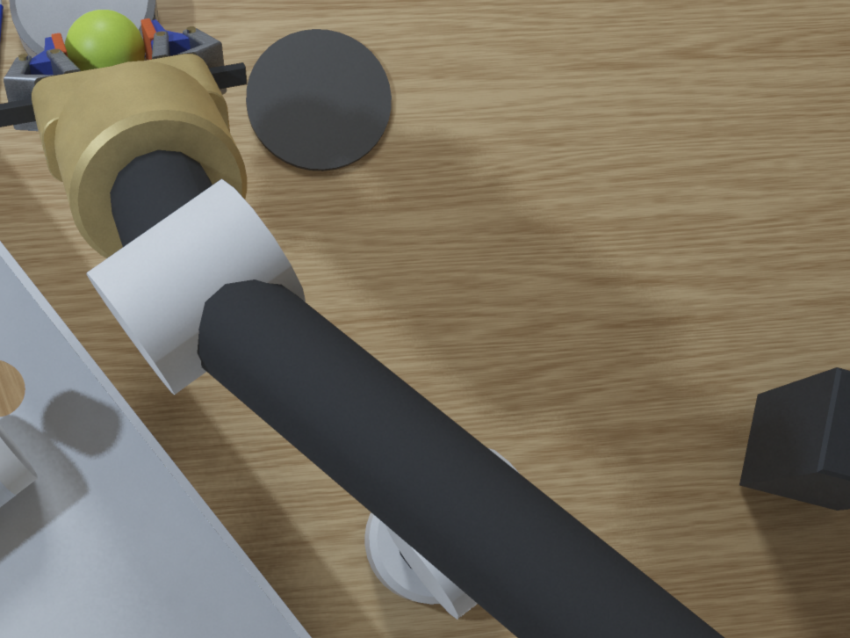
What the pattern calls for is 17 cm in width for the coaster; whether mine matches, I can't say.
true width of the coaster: 9 cm
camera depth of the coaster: 79 cm
